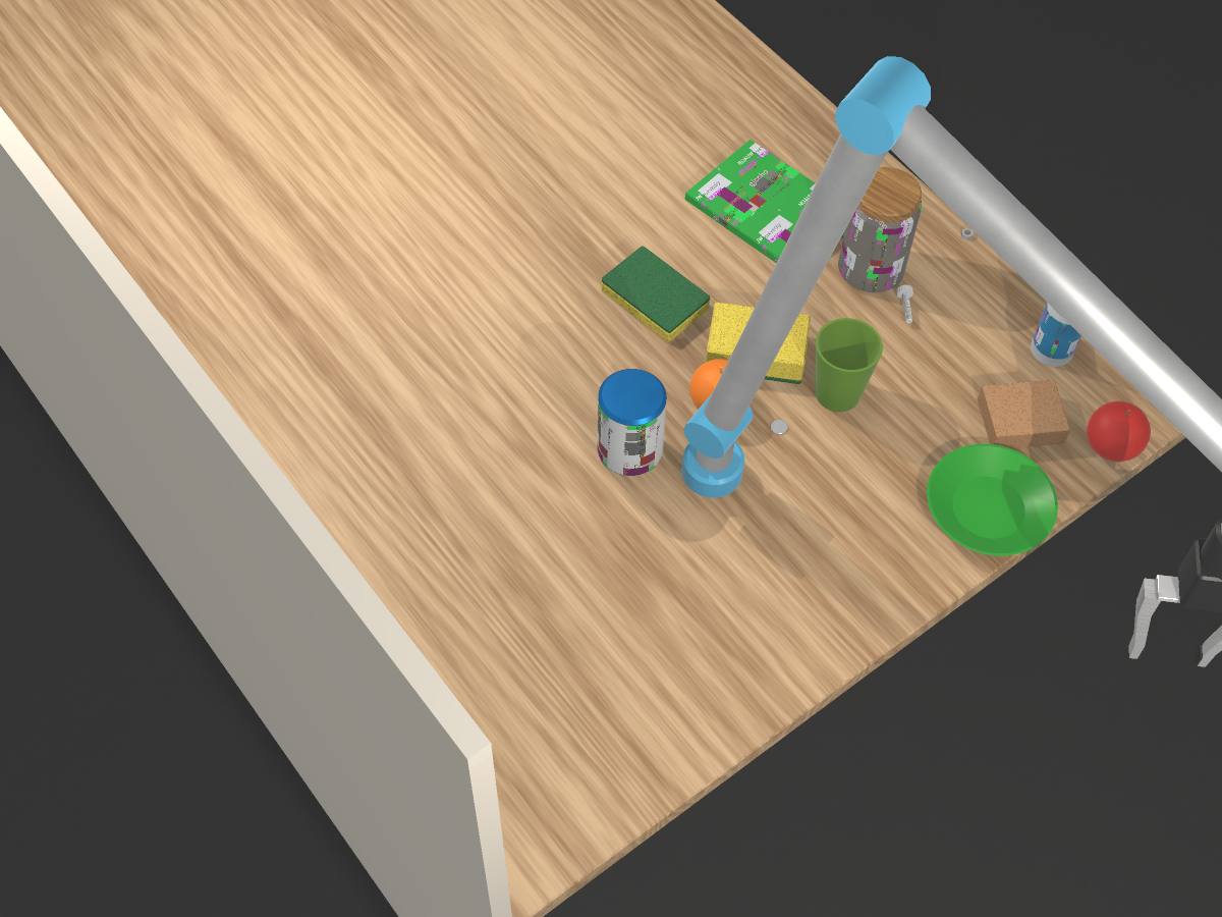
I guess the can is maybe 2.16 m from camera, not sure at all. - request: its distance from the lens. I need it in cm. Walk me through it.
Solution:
Physical size ≈ 7.1 cm
Opposite edges: (598, 422), (664, 422)
Apparent size = 664 − 598 = 66 px
Focal length ≈ 1620 px
Distance = focal length × physical size / apparent size = 1620 × 7.1 / 66 = 174.3 cm
